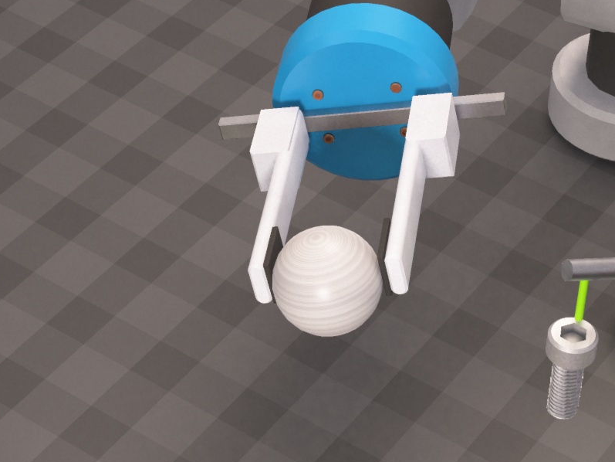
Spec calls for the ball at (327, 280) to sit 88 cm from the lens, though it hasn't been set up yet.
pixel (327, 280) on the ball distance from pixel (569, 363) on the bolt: 10 cm
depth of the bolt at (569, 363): 74 cm
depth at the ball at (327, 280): 76 cm
